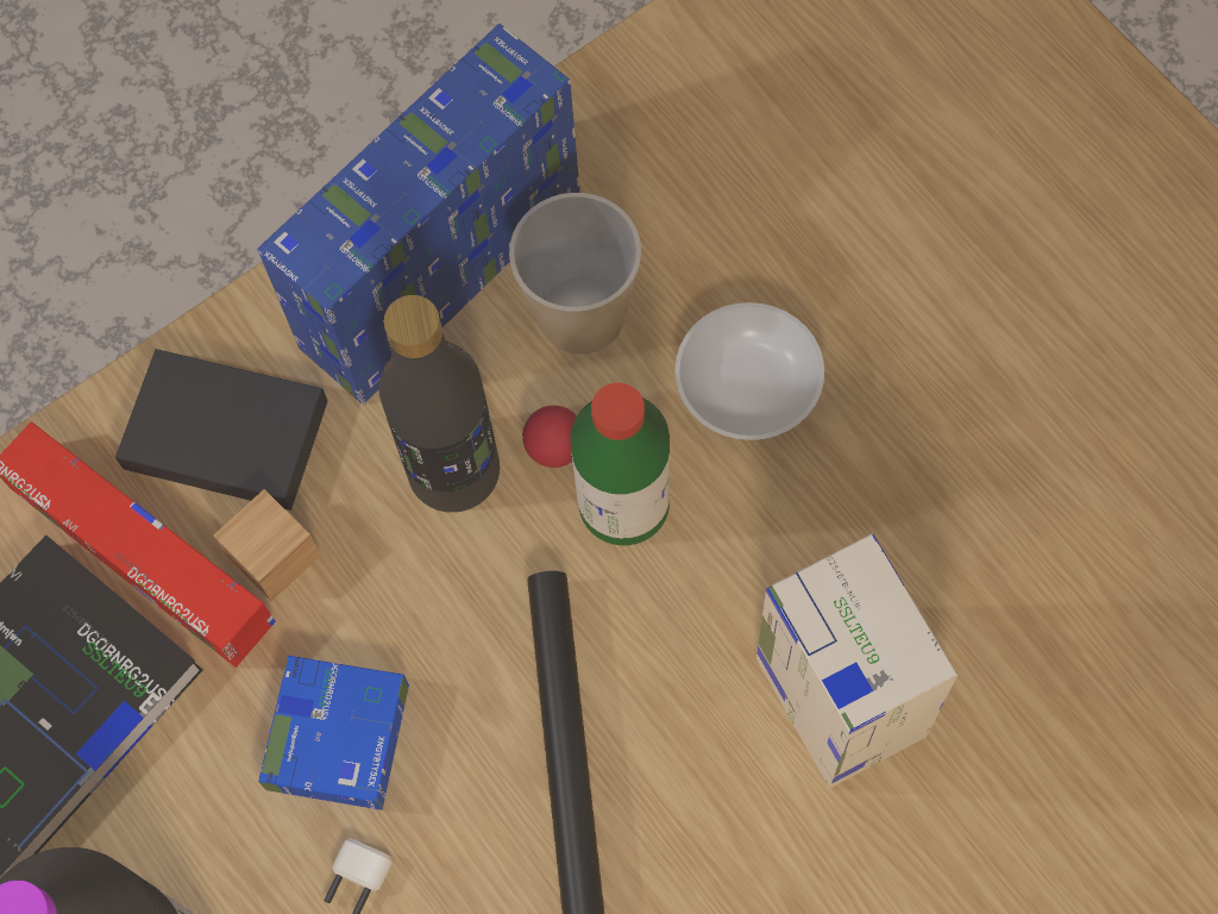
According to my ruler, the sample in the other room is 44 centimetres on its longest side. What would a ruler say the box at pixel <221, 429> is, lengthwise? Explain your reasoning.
Depth ≈ 132.7 cm
Endpoints: (133, 407), (310, 450)
Size in the image = √((310 − 133)² + (450 − 407)²) = 182 px
Focal length ≈ 2070 px
Real size = depth × size in the image ÷ focal length = 132.7 × 182 ÷ 2070 = 11.7 cm
